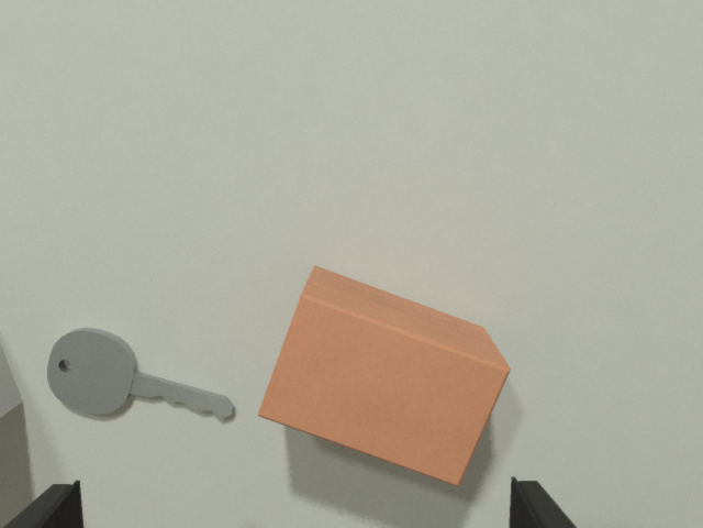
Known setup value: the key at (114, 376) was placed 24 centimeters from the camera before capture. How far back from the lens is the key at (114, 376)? 24 centimeters
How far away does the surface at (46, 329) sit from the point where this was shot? Around 24 centimeters
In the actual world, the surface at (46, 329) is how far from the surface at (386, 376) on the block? Around 14 centimeters
